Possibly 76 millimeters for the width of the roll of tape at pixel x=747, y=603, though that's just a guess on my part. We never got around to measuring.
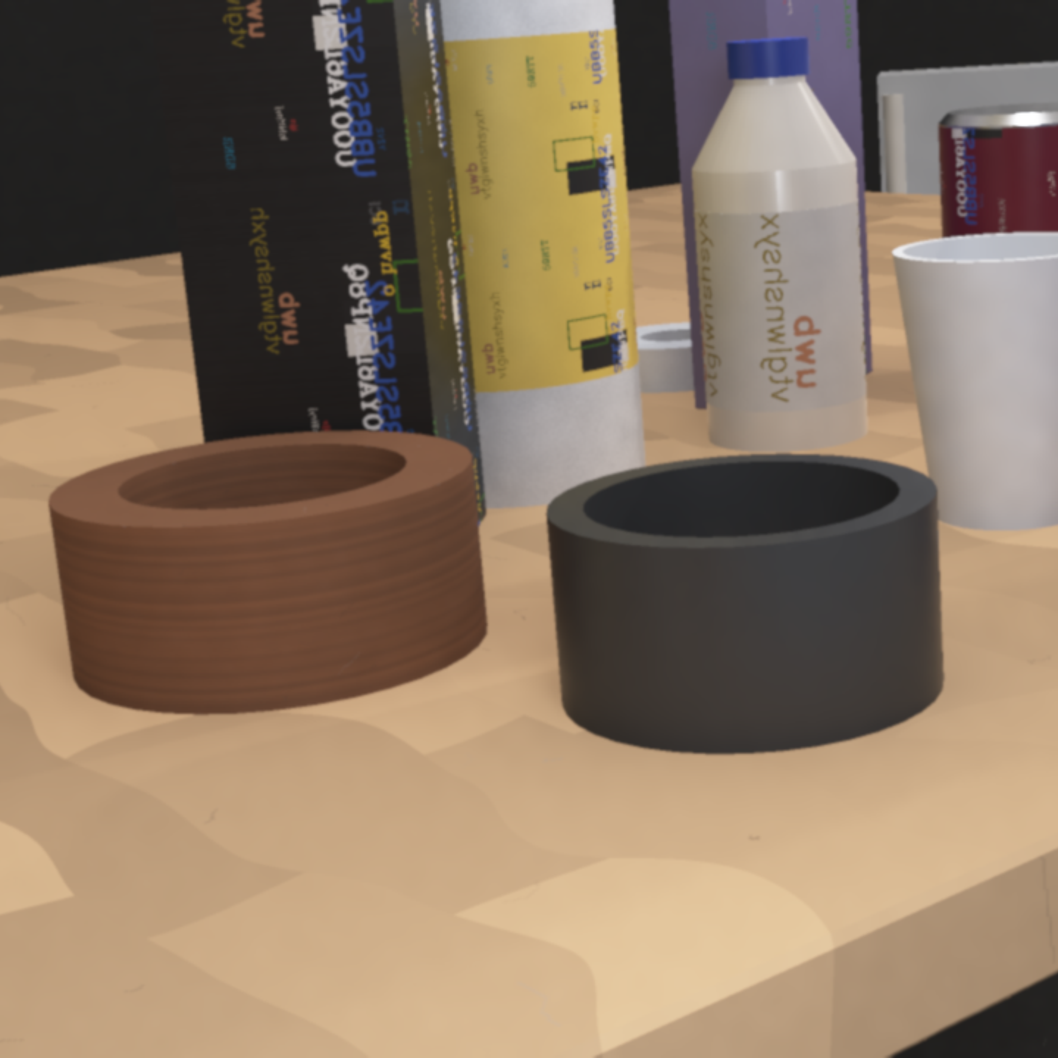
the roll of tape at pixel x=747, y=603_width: 90 millimeters
